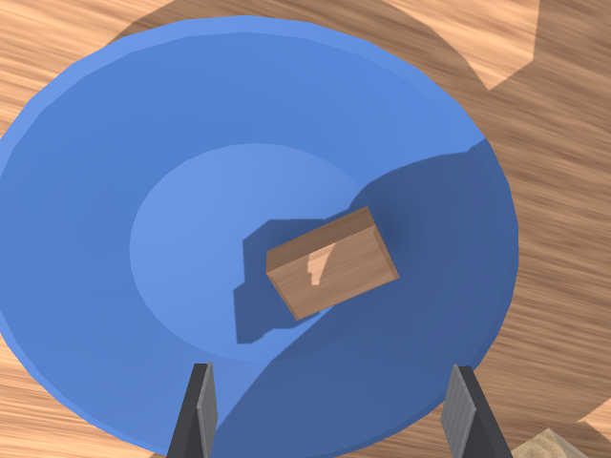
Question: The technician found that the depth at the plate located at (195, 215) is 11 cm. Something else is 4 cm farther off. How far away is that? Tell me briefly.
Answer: Going by the figure you gave, it's 15 cm.

